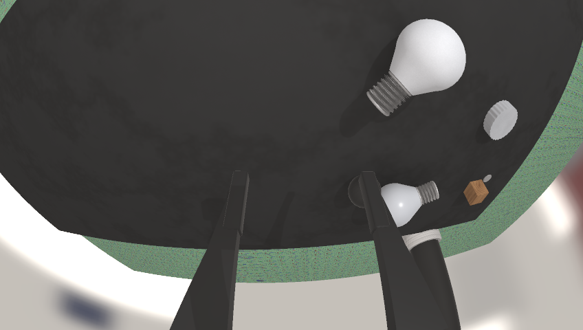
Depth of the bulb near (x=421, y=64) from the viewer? 11.8 centimeters
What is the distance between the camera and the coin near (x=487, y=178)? 28.6 centimeters
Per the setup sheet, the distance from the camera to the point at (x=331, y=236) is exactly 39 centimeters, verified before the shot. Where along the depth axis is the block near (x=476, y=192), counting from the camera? 27.8 centimeters
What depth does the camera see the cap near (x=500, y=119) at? 18.2 centimeters
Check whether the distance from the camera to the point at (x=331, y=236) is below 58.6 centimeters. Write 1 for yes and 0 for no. 1
